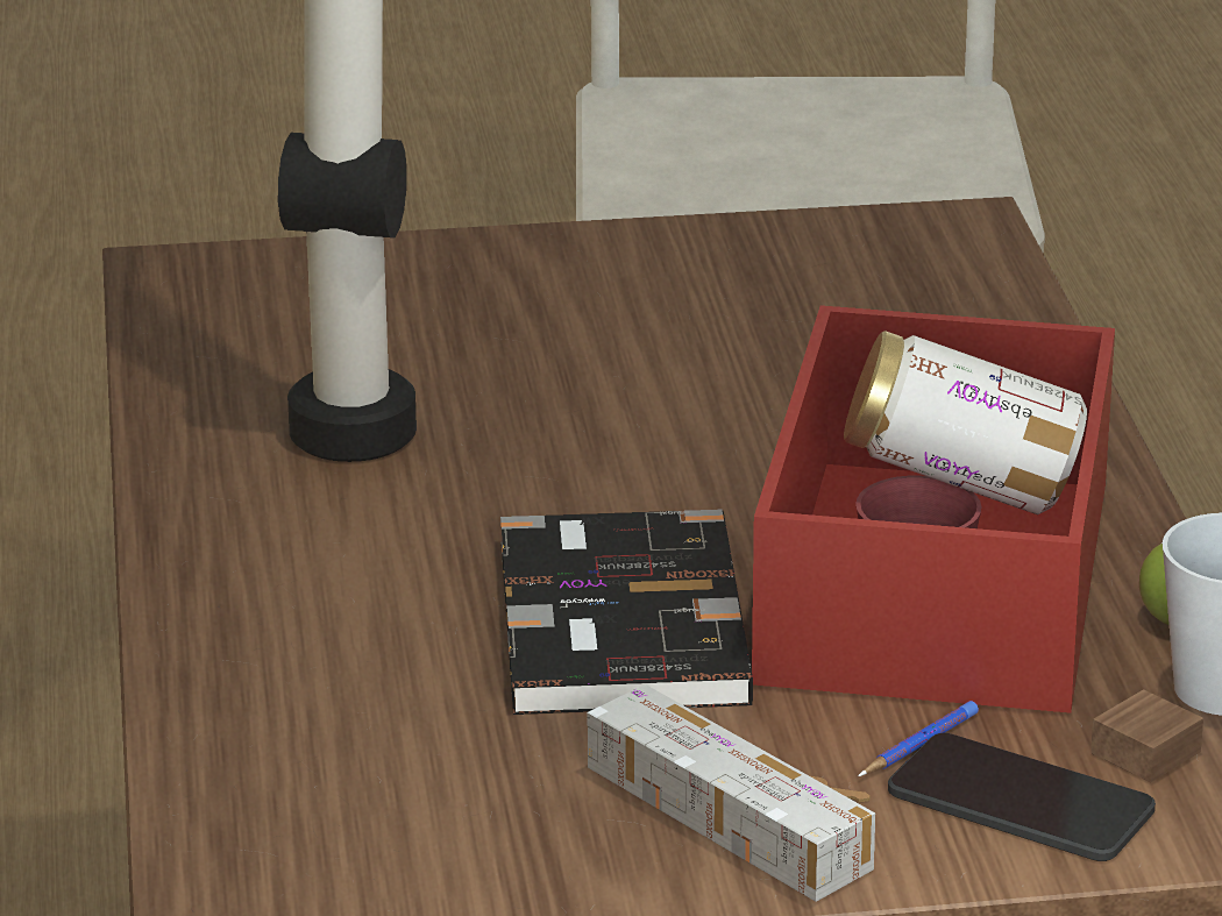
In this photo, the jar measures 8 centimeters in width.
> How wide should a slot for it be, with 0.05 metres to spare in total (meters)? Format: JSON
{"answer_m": 0.13}
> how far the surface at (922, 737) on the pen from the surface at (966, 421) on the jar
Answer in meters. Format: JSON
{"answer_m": 0.21}
